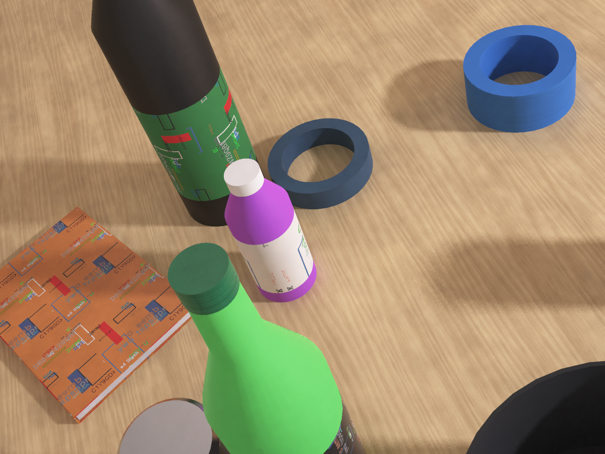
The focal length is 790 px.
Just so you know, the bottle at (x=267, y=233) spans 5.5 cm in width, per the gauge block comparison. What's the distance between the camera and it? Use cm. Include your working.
Actual size = 5.5 cm (given)
Endpoints: (236, 242), (296, 217)
Size in pixels = sqrt((296 - 236)**2 + (242 - 217)**2) = 65 px
Depth = focal length * actual size / size in pixels = 790 * 5.5 / 65 = 66.8 cm
